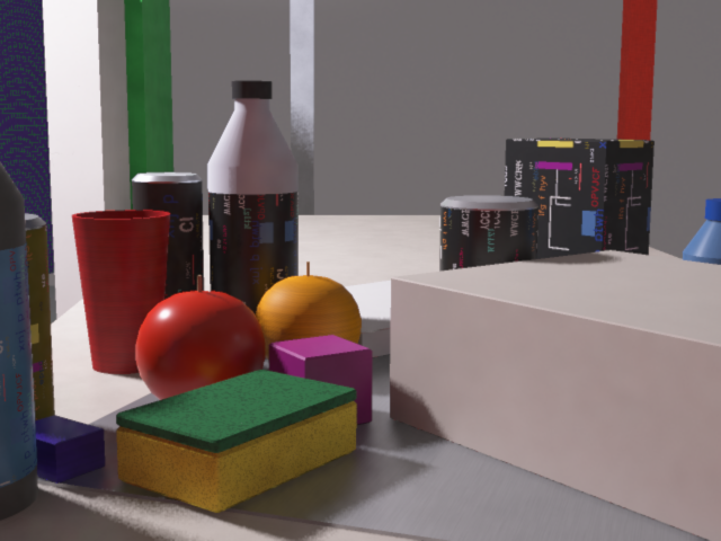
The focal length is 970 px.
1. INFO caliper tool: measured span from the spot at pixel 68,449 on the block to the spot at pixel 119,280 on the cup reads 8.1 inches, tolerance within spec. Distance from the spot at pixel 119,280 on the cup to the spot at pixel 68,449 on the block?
8.1 inches
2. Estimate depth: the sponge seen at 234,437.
17.2 inches
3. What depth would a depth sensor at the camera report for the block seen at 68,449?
18.6 inches
